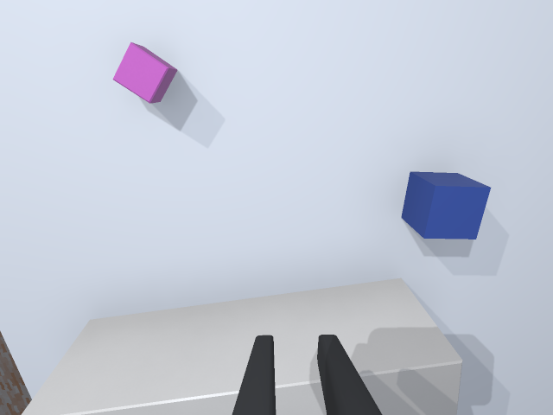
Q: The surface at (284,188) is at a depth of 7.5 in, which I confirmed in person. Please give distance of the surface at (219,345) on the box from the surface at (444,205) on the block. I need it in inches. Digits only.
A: 5.6
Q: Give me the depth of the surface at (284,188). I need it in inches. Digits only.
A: 7.5
